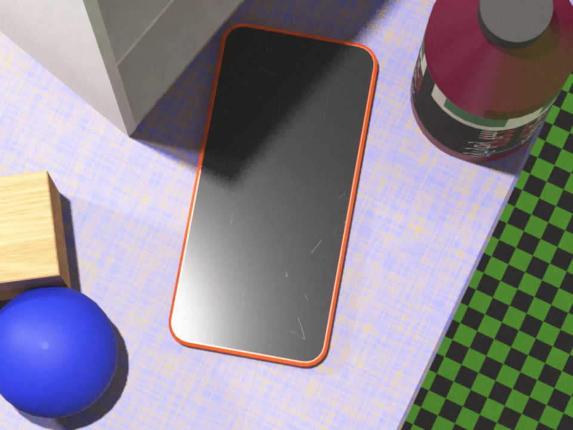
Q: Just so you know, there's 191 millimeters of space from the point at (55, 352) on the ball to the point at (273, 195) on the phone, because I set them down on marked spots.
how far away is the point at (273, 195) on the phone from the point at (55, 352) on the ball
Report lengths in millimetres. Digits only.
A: 191
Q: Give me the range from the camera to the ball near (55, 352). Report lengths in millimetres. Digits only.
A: 1439
